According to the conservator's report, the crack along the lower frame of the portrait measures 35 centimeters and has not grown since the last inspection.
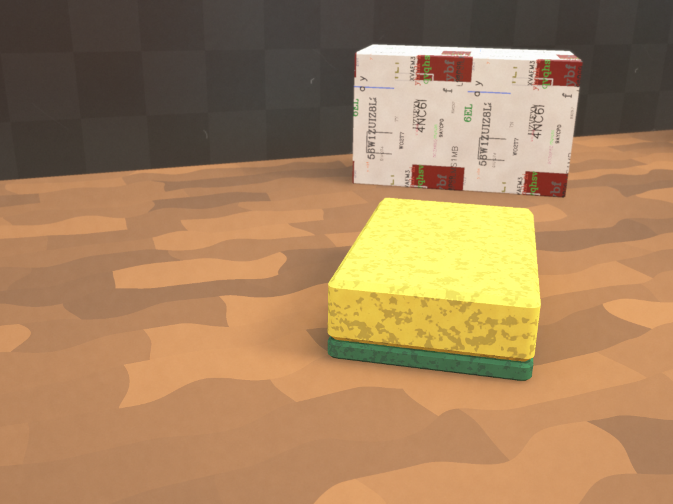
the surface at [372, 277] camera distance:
22 centimeters.
